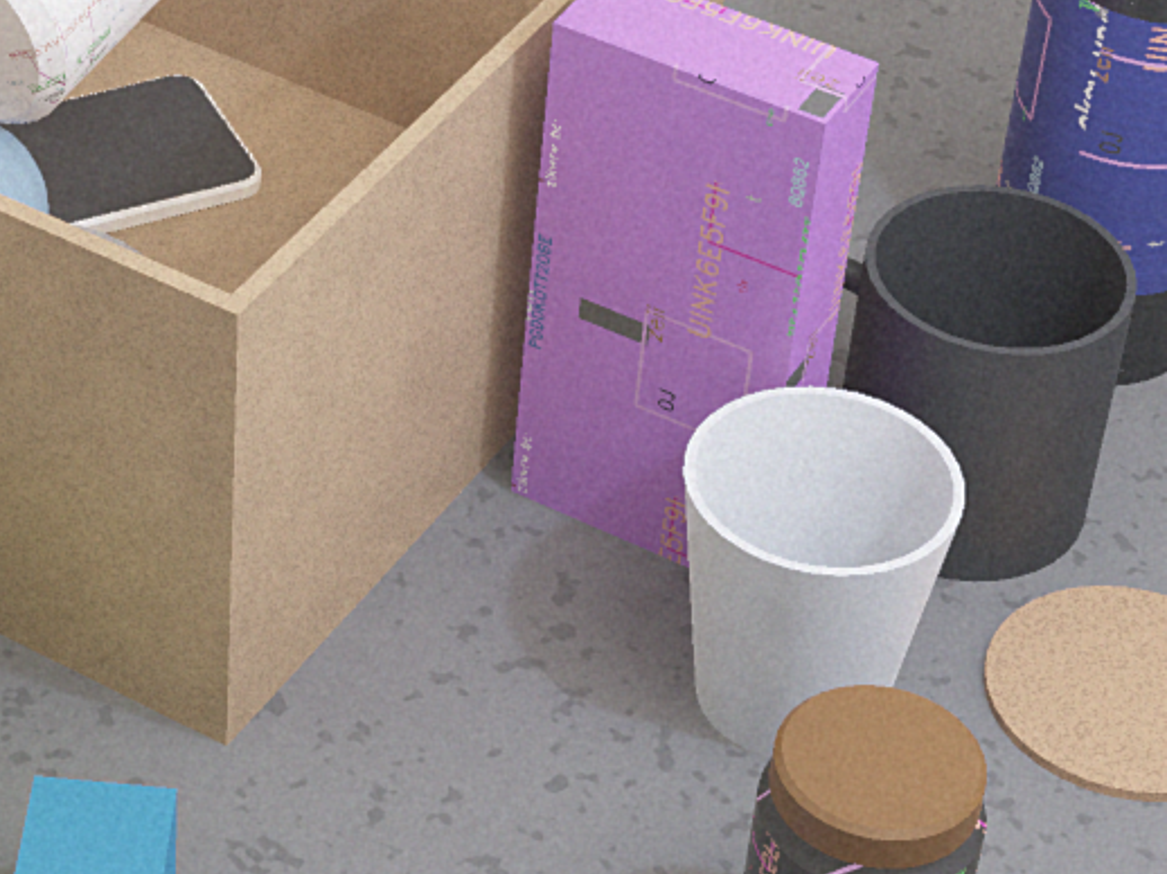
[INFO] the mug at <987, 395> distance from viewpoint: 114.4 cm
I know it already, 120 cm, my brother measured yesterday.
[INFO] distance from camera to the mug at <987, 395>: 120 cm
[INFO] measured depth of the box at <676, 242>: 117.6 cm
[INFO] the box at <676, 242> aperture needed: 9.9 cm
